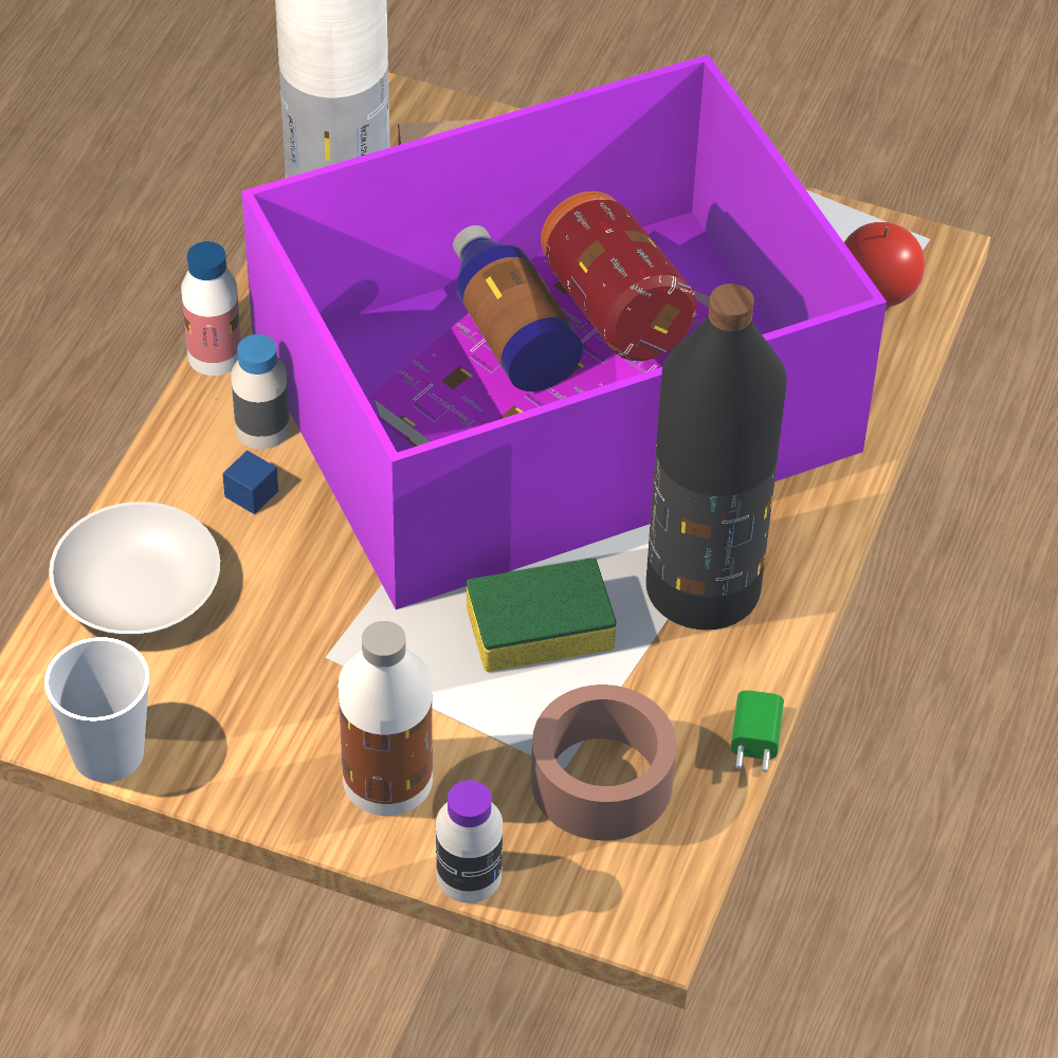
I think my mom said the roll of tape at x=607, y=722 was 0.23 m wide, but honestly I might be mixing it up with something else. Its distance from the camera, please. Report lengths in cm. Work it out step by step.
Actual size ≈ 10.1 cm
Edge pixels: (531, 758), (674, 766)
Size in pixels = √((674 − 531)² + (766 − 758)²) = 143 px
Focal length ≈ 3050 px
Depth = focal length × actual size ÷ size in pixels = 3050 × 10.1 ÷ 143 = 215.4 cm
